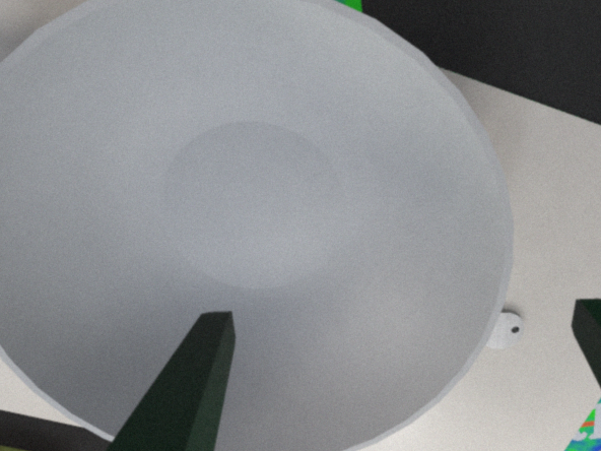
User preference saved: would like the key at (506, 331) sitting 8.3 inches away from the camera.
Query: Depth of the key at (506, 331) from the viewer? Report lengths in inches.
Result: 11 inches
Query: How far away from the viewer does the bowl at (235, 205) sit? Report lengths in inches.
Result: 10 inches
